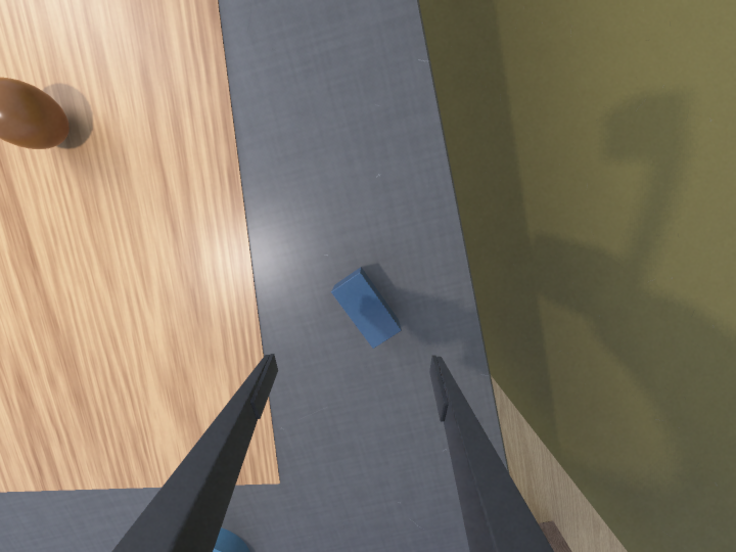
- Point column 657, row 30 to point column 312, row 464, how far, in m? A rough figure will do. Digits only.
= 0.52
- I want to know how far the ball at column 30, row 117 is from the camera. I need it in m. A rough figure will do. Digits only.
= 0.18
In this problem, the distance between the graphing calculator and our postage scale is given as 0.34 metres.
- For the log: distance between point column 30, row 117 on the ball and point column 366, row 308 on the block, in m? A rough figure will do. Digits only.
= 0.26
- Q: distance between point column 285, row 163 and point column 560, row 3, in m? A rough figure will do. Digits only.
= 0.41
